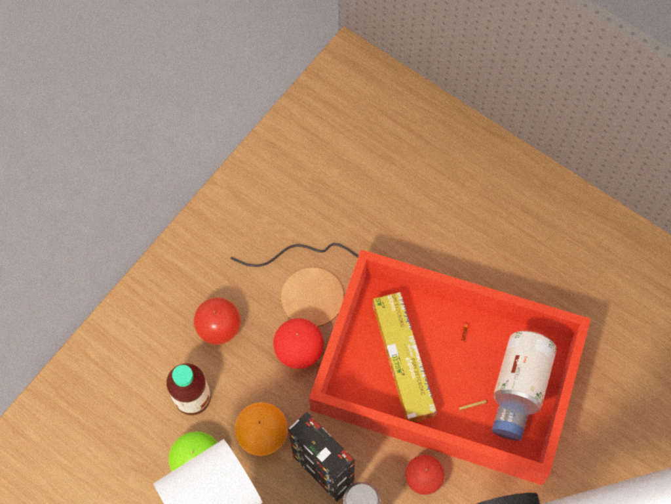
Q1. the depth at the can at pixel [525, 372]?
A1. It's 1.78 m away.

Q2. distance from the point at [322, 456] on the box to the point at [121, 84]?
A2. Just about 1.75 m.

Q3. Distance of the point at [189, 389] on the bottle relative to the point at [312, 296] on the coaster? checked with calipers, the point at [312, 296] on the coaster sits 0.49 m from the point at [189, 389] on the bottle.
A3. I get 0.49 m.

